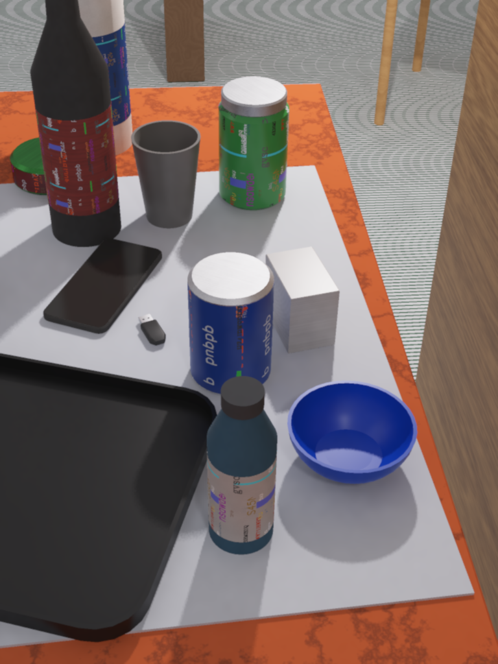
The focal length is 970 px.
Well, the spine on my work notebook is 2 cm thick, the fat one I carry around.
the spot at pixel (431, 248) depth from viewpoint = 223.4 cm
